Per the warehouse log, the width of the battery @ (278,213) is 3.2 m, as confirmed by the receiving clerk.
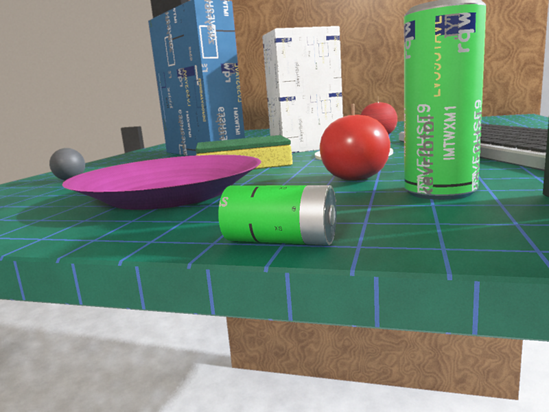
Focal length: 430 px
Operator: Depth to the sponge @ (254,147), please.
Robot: It's roughly 49.6 centimeters from the lens.
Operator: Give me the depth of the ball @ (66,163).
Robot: 51 centimeters, roughly.
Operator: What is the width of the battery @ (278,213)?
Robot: 3.2 m can't be right. It looks like about 3.2 centimeters.
